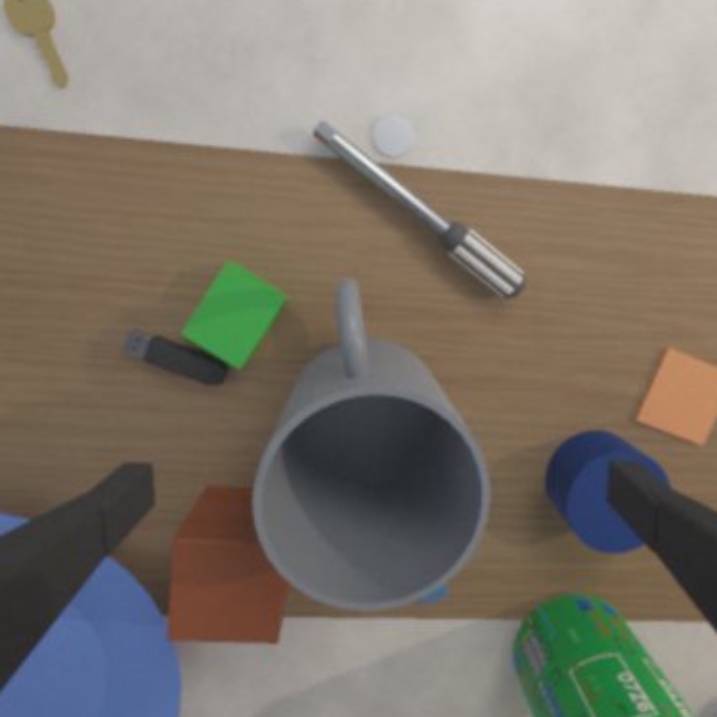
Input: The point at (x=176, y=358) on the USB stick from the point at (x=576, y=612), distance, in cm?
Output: Estimated: 26.6 cm.
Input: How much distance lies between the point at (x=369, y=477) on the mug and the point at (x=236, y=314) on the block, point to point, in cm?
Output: About 11.7 cm apart.
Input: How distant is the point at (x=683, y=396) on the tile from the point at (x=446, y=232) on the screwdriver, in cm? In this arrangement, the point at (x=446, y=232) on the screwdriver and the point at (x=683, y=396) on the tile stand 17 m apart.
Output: 17 m can't be right. It looks like about 17.4 cm.
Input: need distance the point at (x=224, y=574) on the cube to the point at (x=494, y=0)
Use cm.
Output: Estimated: 31.4 cm.
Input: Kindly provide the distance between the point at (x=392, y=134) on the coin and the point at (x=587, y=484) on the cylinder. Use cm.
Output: Around 21.3 cm.
